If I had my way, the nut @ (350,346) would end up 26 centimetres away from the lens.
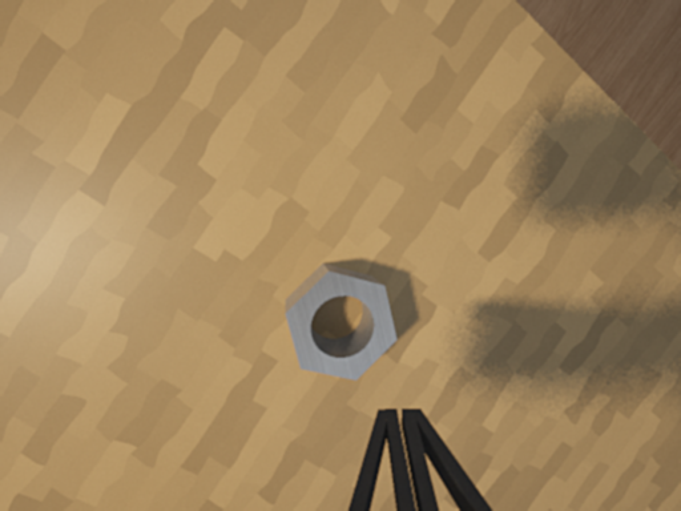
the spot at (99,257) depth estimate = 13.4 centimetres
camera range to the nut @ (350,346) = 14.2 centimetres
